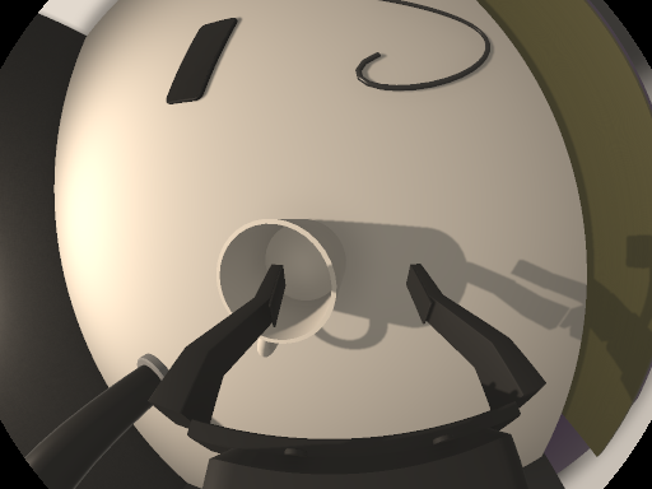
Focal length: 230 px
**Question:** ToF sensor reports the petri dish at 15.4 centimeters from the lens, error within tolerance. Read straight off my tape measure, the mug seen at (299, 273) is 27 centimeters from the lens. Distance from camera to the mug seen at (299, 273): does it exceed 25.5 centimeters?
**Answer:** Yes.

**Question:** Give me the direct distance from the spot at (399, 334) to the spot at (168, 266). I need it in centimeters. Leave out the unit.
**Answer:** 35.6

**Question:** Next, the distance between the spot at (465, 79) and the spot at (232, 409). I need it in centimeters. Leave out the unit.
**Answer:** 65.1

